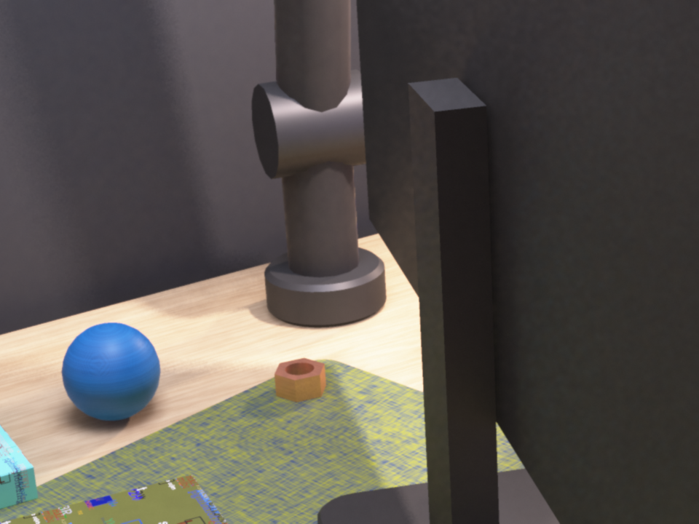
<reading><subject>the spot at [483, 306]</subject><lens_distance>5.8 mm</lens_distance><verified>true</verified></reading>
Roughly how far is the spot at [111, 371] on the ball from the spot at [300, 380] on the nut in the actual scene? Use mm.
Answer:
131 mm
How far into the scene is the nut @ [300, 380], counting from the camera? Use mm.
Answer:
1118 mm
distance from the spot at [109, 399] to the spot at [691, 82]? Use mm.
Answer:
642 mm
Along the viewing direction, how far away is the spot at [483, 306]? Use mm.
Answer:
It looks closer to 803 mm, so I'd double-check that 5.8 mm.
